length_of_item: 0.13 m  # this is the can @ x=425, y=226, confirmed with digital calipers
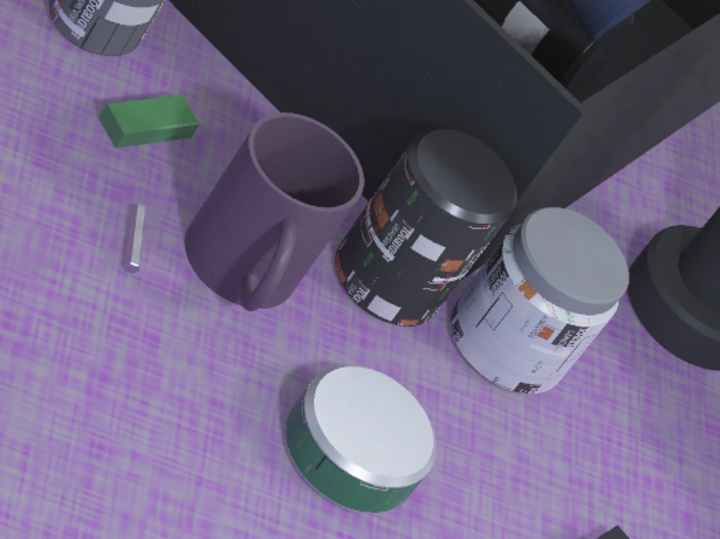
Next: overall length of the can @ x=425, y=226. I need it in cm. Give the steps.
Actual size = 13.0 cm (from the question)
No estimate is needed, so the answer is 13.0 cm.
